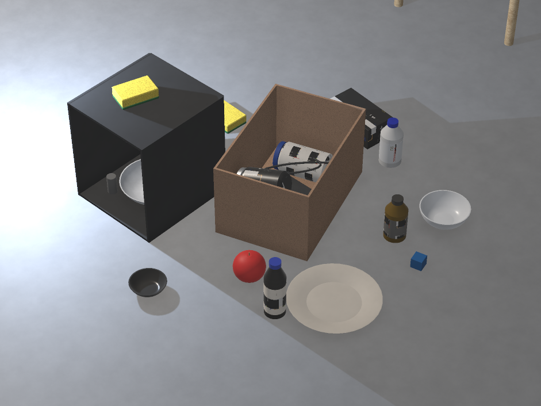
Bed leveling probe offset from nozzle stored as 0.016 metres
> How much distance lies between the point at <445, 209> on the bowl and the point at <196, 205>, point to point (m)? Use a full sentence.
Taking depth into account, the point at <445, 209> on the bowl and the point at <196, 205> are 0.66 metres apart.
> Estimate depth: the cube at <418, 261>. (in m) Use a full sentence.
The camera is separated from the cube at <418, 261> by 3.61 metres.
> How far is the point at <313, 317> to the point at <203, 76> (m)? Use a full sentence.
The Euclidean distance from the point at <313, 317> to the point at <203, 76> measures 1.02 metres.
